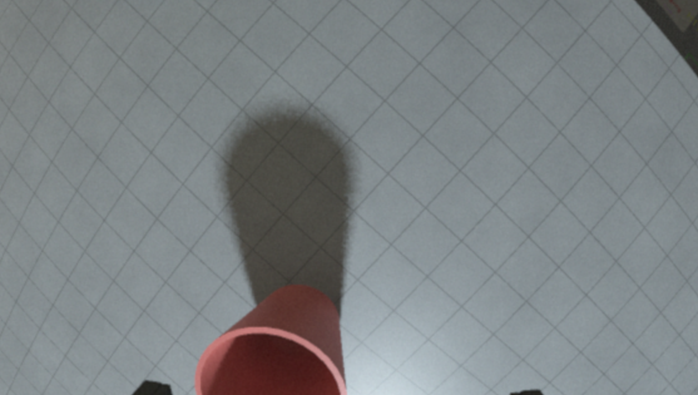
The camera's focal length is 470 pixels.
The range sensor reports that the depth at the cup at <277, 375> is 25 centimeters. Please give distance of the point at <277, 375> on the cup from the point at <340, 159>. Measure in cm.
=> 12.7
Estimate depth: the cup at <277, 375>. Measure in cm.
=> 25
